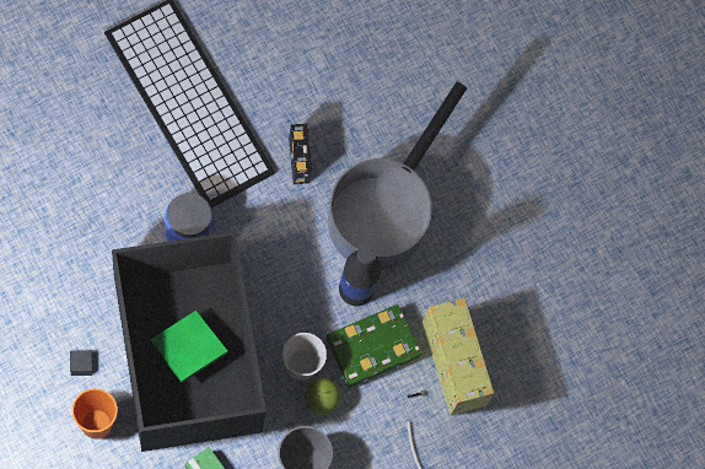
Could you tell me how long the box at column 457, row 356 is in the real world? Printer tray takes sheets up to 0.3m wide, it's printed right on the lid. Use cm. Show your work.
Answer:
Depth: about 393.9 cm
Opposite edges: (441, 303), (473, 409)
Span in pixels = sqrt((473 - 441)^2 + (409 - 303)^2) = 111 px
Focal length: about 2400 px
Actual span = depth * span in pixels / focal length = 393.9 * 111 / 2400 = 18.2 cm
